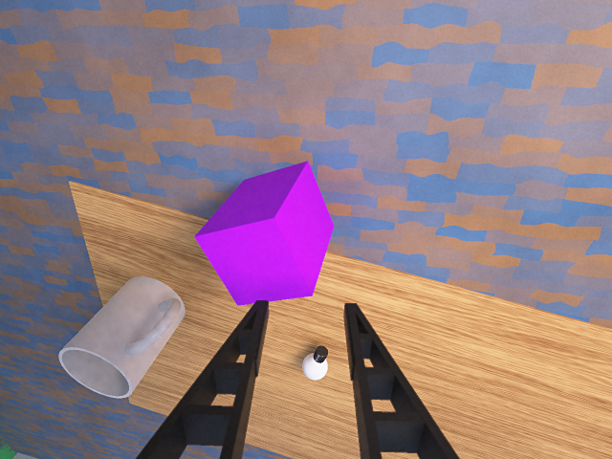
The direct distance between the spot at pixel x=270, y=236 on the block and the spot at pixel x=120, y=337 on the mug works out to 19.5 cm.
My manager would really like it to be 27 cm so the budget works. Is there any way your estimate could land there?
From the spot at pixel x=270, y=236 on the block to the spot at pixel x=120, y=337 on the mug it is 19.5 cm.
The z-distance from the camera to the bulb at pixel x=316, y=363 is 33.1 cm.
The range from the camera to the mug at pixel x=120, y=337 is 29.4 cm.
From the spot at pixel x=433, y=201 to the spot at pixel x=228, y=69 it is 15.9 cm.
